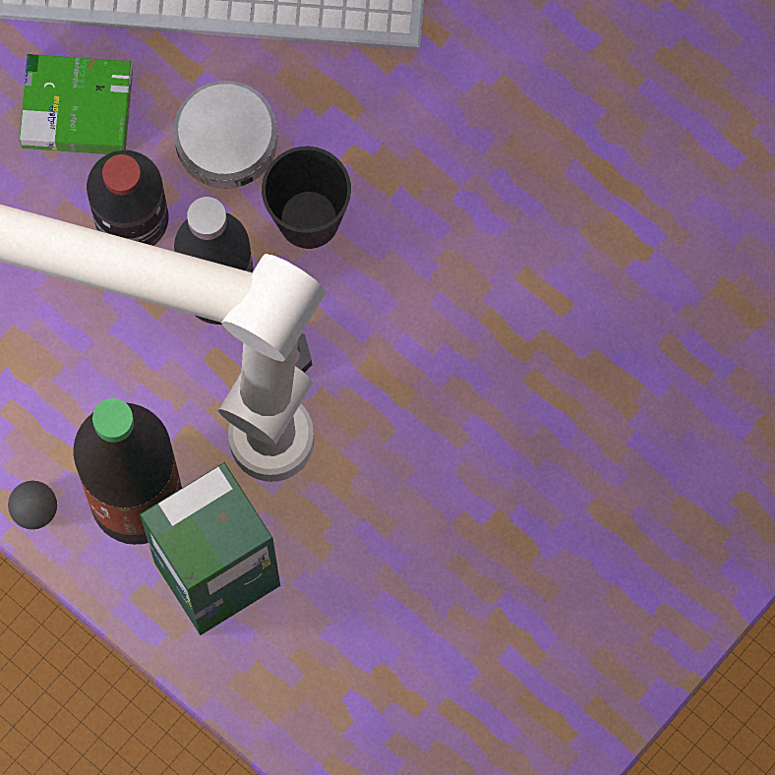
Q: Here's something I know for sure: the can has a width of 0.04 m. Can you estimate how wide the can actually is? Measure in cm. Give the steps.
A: Physical size = 4.0 cm (given)
So the width is 4.0 cm.
